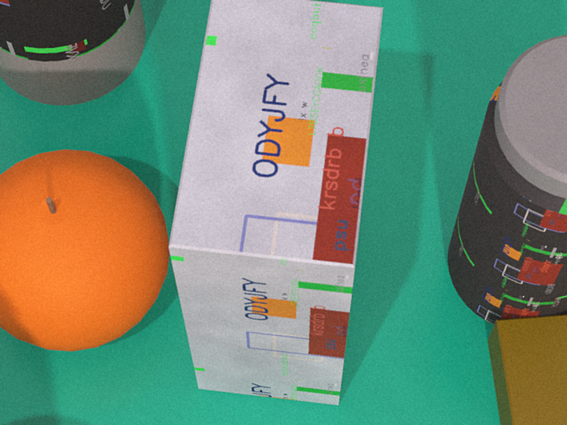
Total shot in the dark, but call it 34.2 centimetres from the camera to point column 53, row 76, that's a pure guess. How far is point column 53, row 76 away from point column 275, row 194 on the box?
That's roughly 20.5 centimetres.
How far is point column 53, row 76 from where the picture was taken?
59.9 centimetres.
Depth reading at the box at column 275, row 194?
I'd say 43 centimetres.
